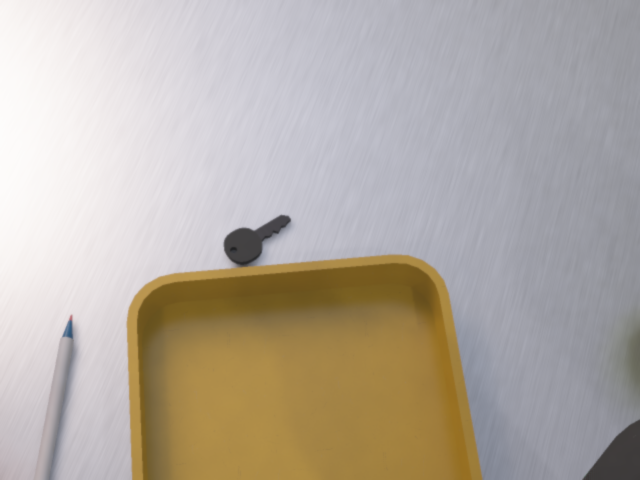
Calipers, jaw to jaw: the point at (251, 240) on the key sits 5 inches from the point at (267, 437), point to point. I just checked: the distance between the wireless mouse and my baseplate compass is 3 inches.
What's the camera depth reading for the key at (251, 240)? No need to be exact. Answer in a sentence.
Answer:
It's 28 inches away.
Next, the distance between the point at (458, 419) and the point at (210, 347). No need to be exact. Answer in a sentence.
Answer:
It comes to 6 inches.
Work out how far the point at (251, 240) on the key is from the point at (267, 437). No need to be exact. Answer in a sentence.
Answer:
I get 5 inches.
